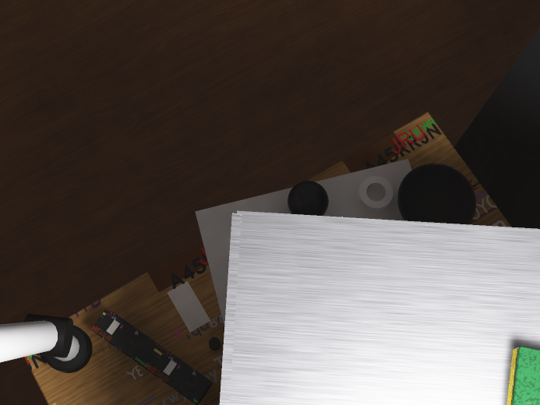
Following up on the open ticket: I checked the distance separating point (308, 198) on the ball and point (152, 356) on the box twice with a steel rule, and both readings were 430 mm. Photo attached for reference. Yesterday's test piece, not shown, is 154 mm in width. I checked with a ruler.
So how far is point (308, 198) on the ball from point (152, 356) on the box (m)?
0.43 m
